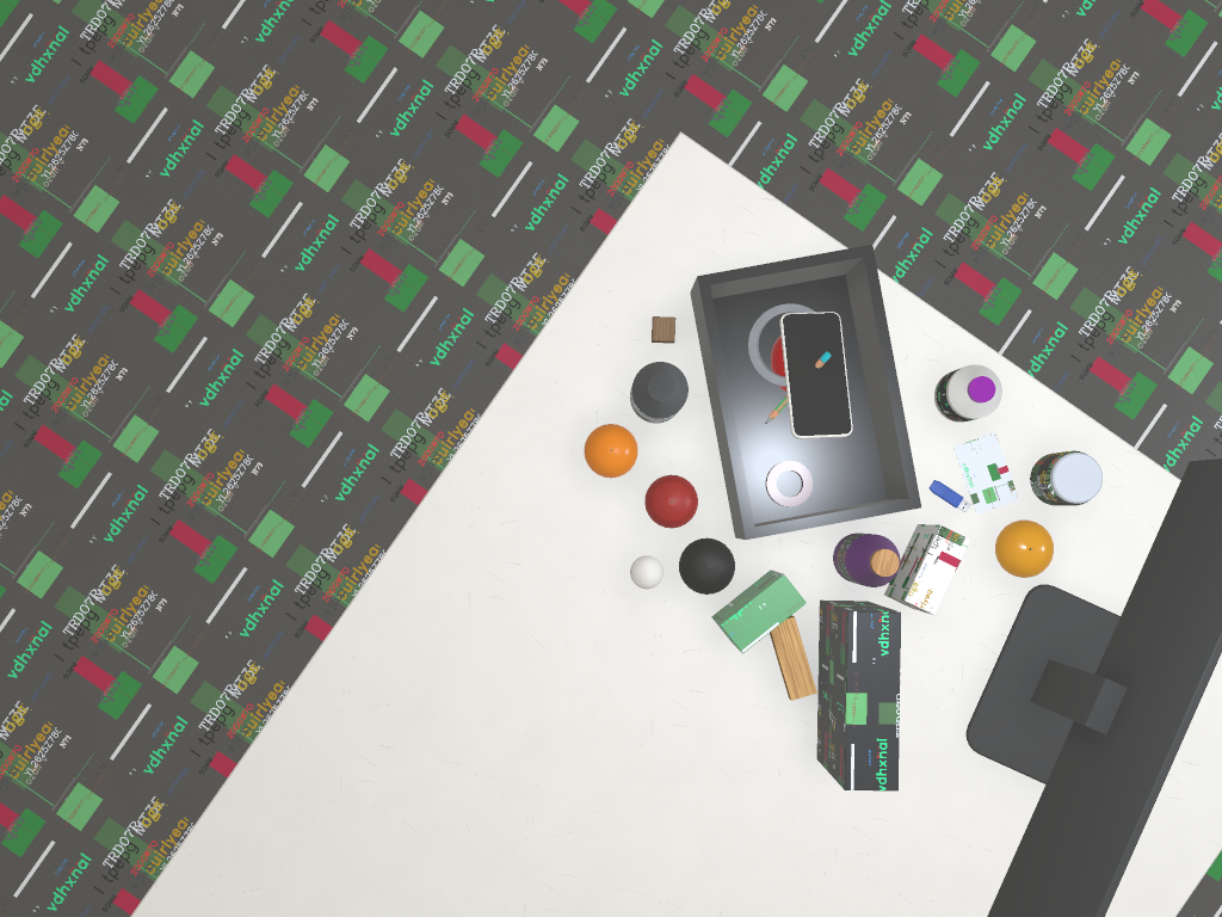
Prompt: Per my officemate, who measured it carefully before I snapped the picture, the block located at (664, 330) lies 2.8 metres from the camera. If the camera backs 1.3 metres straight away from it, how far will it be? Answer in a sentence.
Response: That comes to 4.1 metres.

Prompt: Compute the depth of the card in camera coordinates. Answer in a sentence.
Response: The distance between the lens and the card is 2.83 metres.

